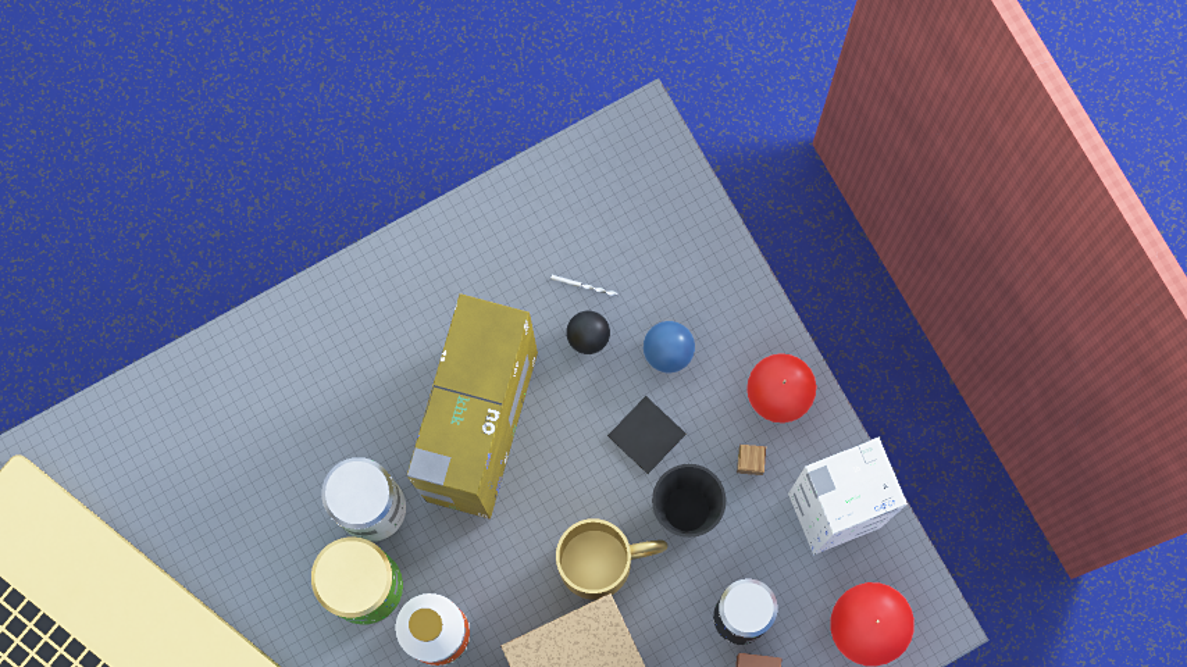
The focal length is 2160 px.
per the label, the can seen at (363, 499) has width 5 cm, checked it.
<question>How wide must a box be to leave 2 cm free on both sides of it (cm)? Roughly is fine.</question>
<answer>9 cm</answer>
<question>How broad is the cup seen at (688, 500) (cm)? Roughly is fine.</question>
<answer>approximately 6 cm</answer>
